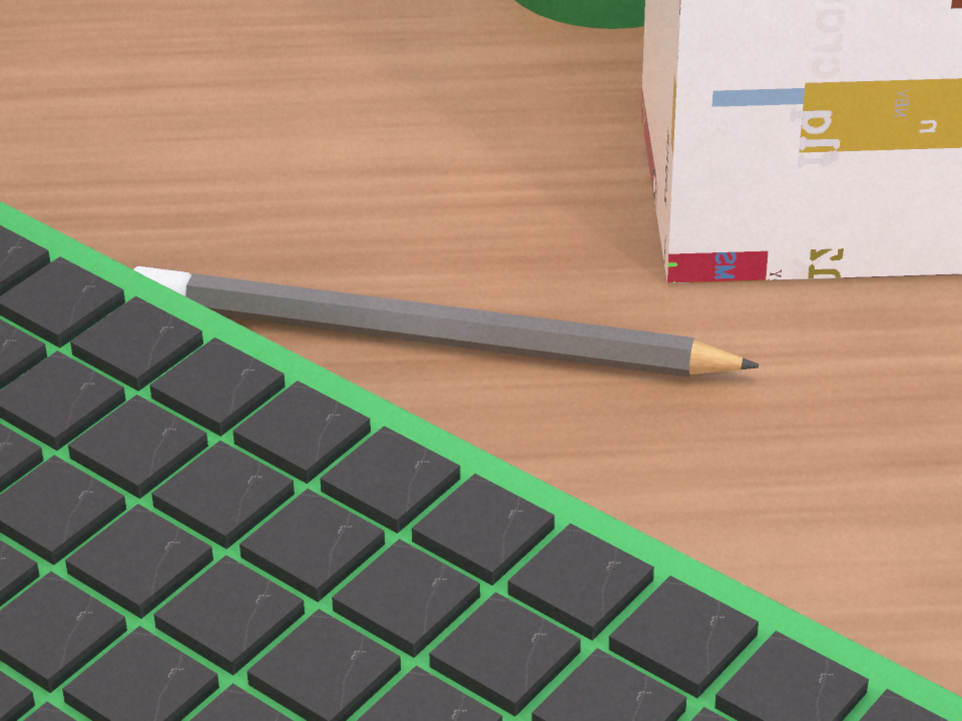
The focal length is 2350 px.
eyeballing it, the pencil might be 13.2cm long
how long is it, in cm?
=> 10.8 cm.
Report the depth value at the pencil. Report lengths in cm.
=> 42.4 cm.
